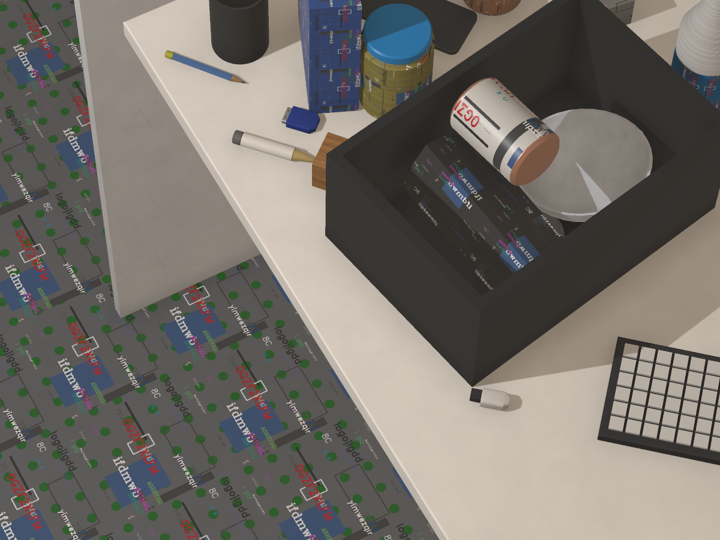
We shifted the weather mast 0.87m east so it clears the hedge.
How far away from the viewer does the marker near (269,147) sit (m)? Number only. 2.93
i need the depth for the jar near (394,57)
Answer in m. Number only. 2.85
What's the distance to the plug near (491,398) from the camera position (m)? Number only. 2.75
